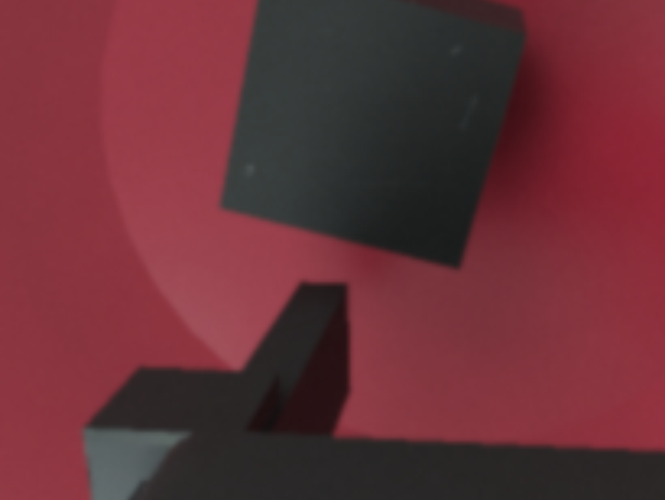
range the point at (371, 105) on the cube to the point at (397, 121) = 0.2 in
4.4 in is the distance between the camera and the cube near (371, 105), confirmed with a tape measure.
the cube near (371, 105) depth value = 4.4 in
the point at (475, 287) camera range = 6.4 in
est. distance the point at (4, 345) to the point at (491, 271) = 3.9 in
